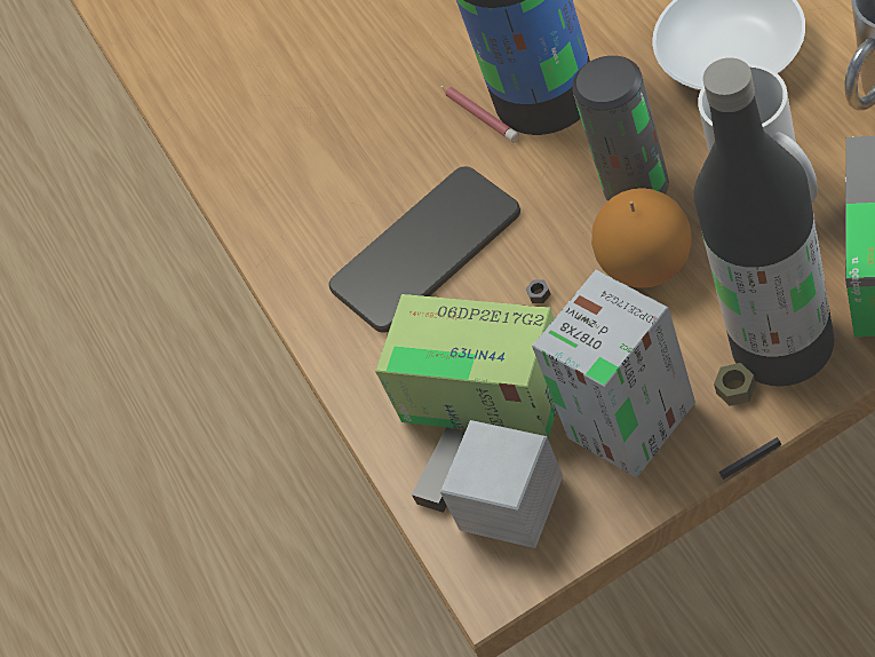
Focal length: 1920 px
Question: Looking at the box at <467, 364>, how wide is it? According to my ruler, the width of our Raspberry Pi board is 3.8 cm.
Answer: 12 cm

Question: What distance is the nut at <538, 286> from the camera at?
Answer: 149 cm

